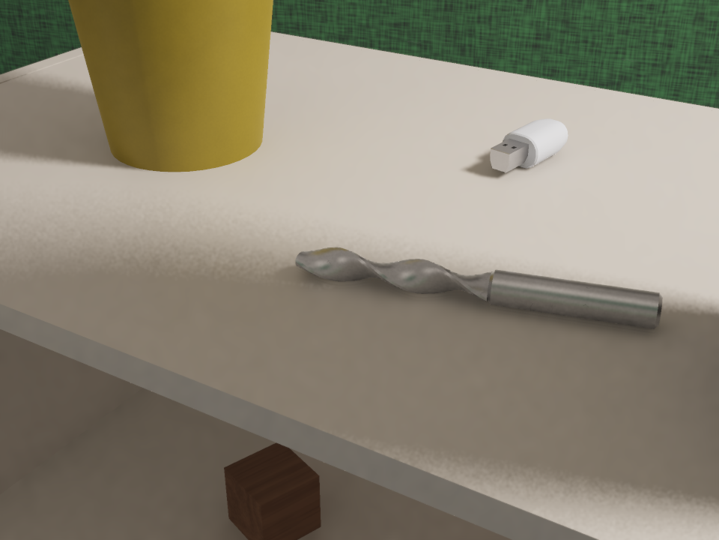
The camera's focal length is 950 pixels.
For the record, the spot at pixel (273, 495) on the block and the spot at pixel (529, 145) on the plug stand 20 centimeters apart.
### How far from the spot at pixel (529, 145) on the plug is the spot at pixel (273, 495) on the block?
20 centimeters.

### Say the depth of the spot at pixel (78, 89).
40.1 centimeters.

